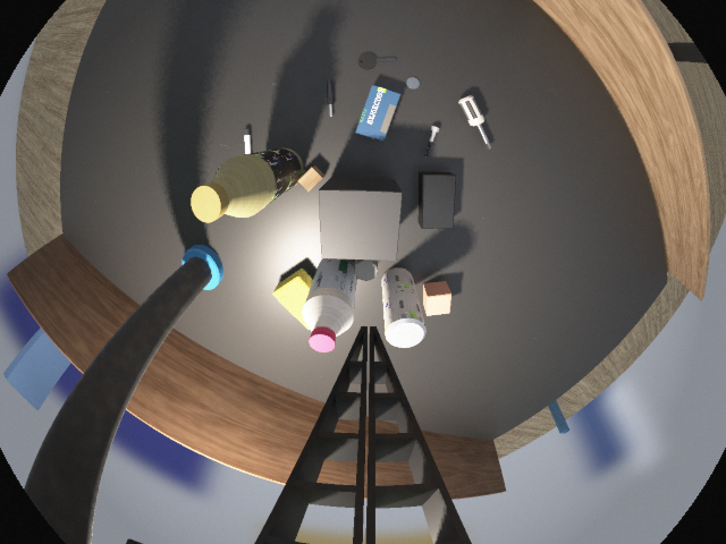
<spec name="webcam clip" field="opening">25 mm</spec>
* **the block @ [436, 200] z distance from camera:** 322 mm
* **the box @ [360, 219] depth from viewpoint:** 277 mm
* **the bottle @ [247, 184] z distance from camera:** 193 mm
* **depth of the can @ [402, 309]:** 312 mm
